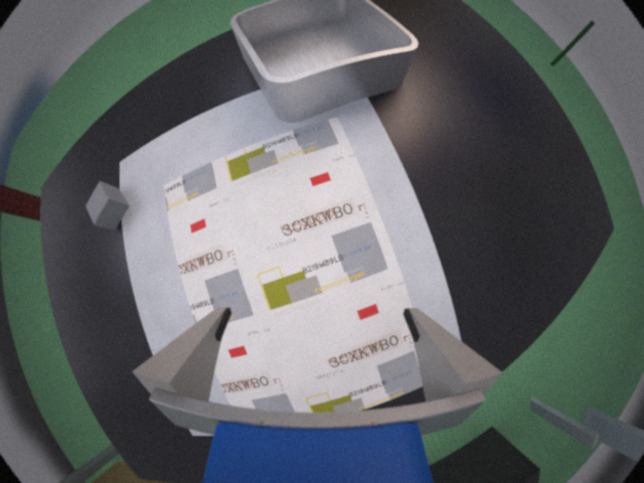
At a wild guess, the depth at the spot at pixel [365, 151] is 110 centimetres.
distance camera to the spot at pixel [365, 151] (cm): 22.8
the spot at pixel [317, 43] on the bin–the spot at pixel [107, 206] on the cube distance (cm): 33.2
